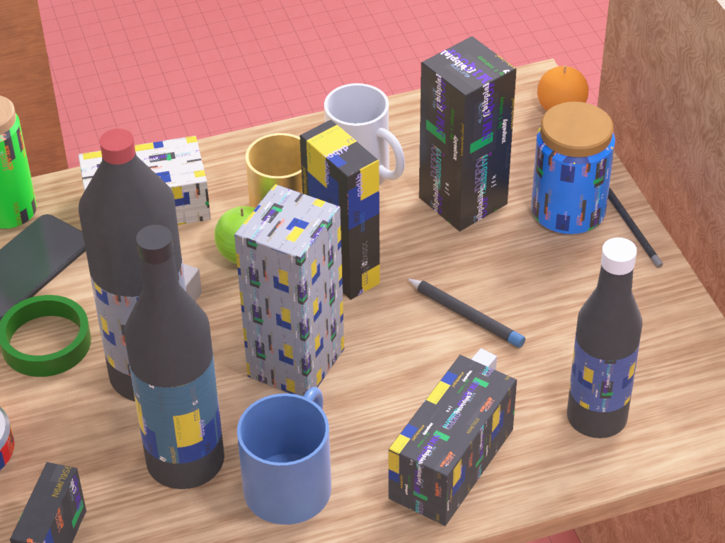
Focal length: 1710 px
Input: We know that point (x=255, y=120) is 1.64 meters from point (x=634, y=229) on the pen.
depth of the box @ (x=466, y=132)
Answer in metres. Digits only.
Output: 1.76
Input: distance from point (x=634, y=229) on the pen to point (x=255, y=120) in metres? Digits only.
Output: 1.64
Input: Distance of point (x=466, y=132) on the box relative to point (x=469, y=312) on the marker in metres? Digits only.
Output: 0.19
